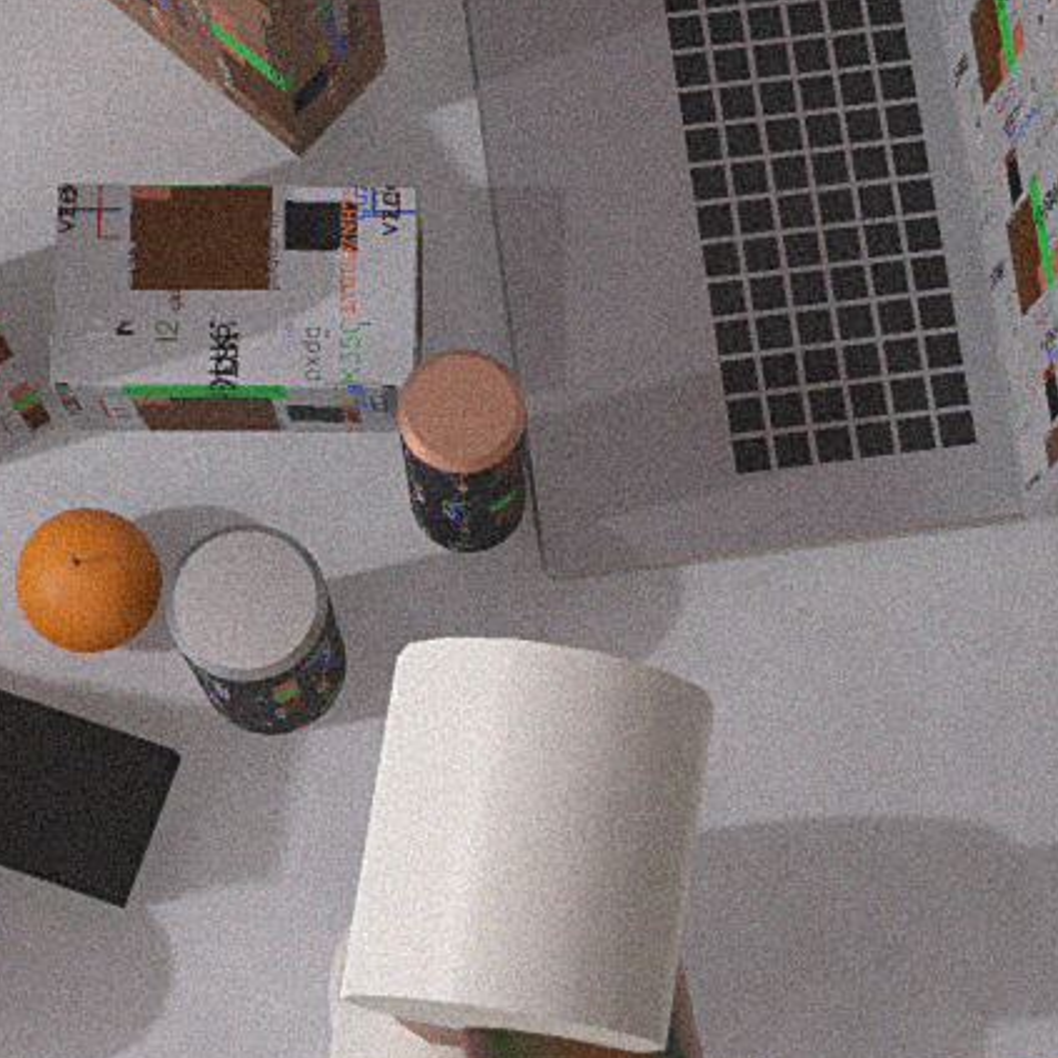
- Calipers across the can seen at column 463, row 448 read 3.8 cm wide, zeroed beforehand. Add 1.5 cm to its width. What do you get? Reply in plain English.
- It works out to 5.3 cm.
